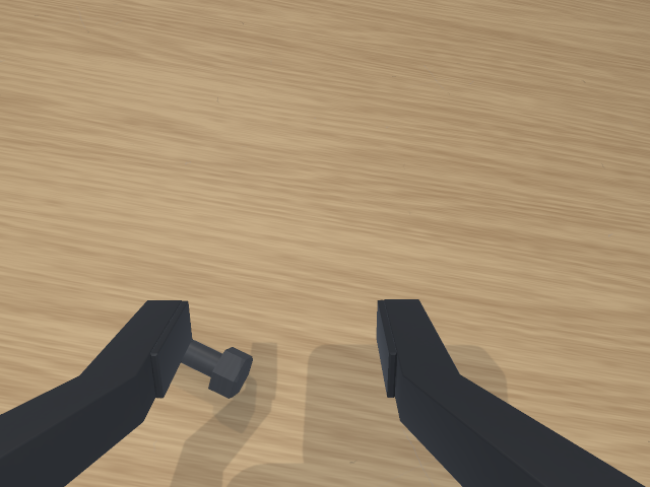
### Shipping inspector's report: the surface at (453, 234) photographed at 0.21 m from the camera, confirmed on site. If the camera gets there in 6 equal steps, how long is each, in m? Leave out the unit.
0.035

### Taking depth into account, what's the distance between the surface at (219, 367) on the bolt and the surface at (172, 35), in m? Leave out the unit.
0.183

